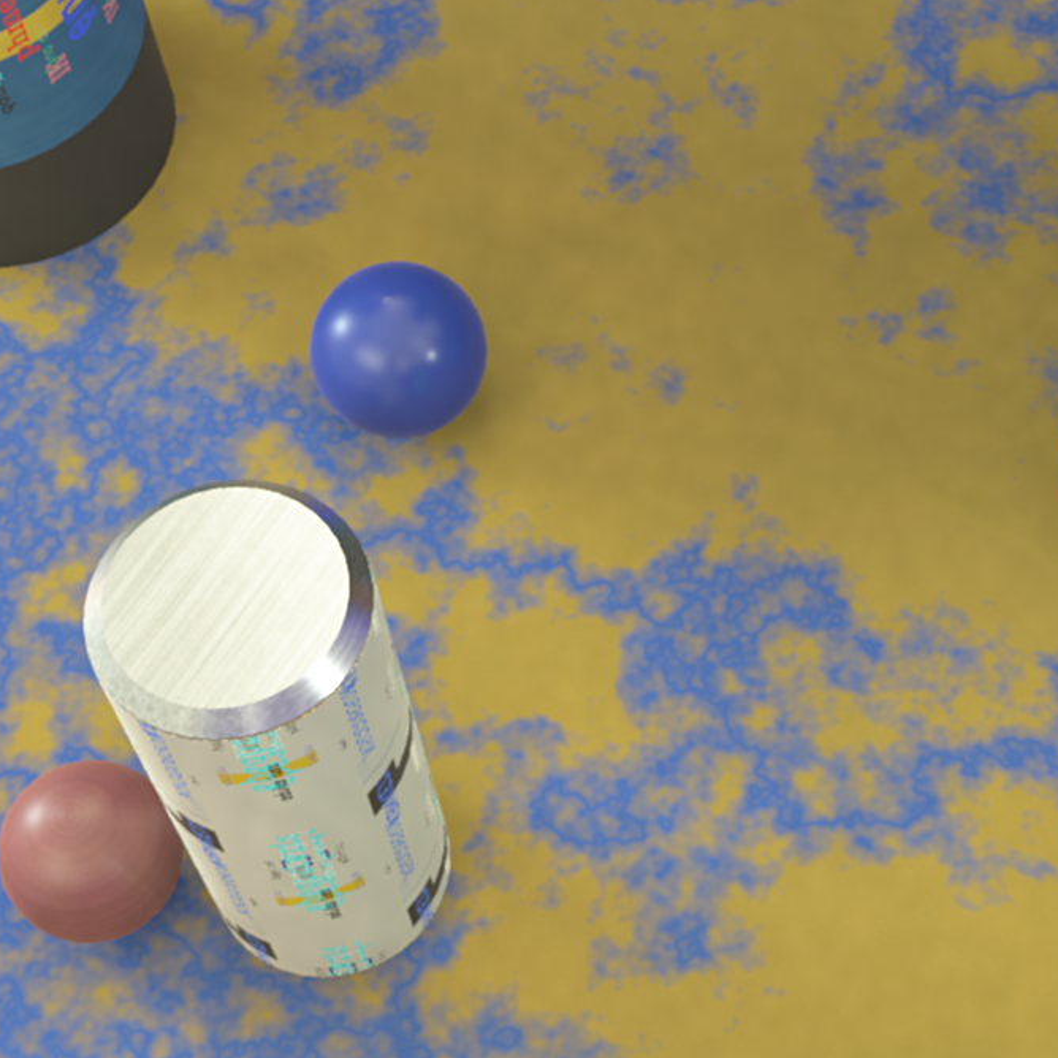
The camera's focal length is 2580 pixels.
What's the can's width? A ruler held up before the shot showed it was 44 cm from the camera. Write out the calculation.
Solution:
Distance from the camera = 44.0 cm (given)
Opposite edges: (157, 789), (399, 668)
Size in the image = sqrt((399 - 157)**2 + (789 - 668)**2) = 271 px
True size = distance from the camera * size in the image / focal length = 44.0 * 271 / 2580 = 4.6 cm
